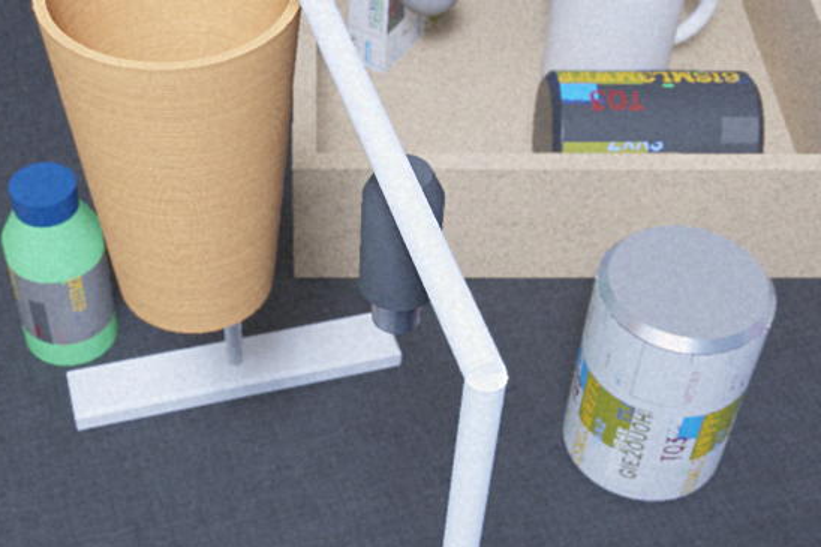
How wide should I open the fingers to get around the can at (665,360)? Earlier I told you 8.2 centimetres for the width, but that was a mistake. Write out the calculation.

Distance ≈ 57.3 cm
Opposite edges: (583, 336), (745, 390)
Size in pixels = √((745 - 583)² + (390 - 336)²) = 171 px
Focal length ≈ 1350 px
True size = distance × size in pixels / focal length = 57.3 × 171 / 1350 = 7.3 cm
